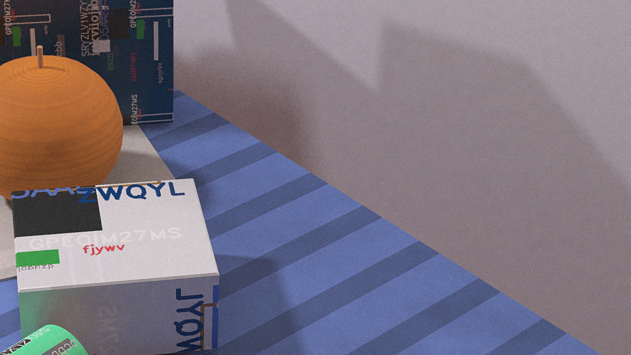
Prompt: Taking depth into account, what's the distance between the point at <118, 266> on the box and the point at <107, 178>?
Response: The distance is about 12.8 centimetres.

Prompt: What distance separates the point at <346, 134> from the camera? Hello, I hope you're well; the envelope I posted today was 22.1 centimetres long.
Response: 113 centimetres from the camera.

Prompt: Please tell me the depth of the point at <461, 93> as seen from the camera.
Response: The depth is 101.7 centimetres.

